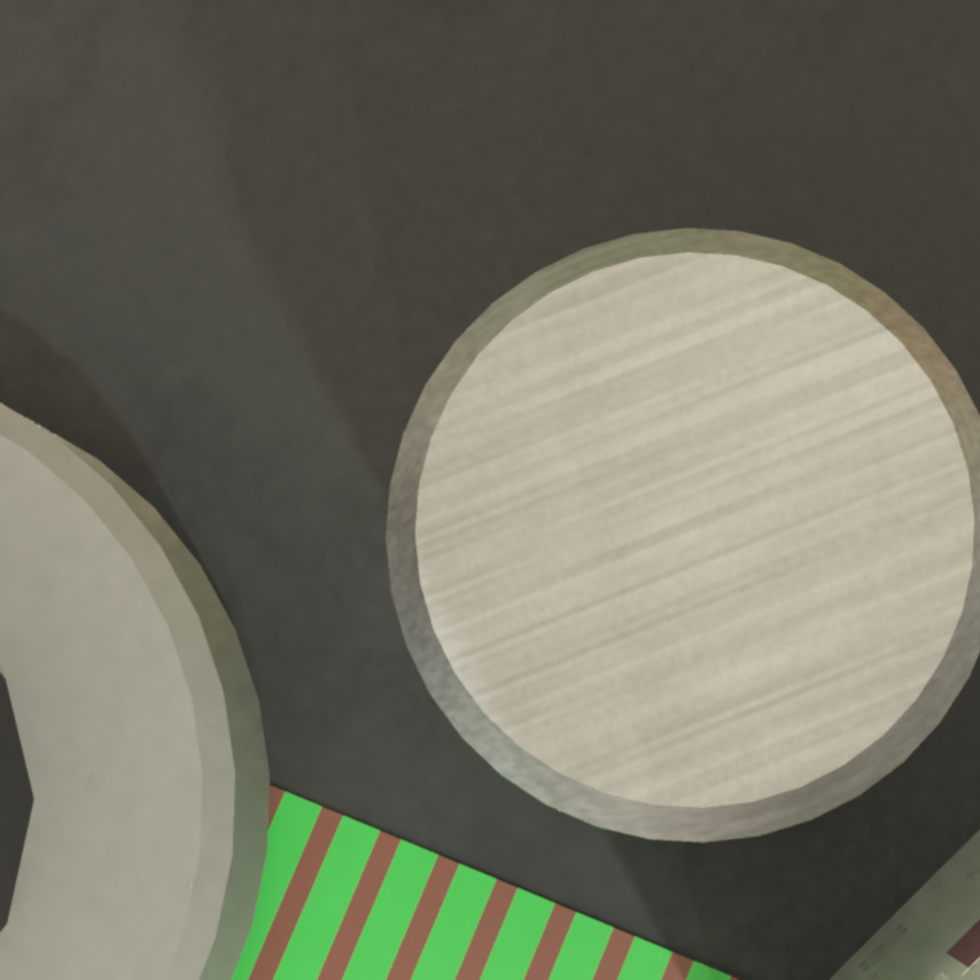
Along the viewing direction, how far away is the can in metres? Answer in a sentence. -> The can is at a depth of 0.269 metres.
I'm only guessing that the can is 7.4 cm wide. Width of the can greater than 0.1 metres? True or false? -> false
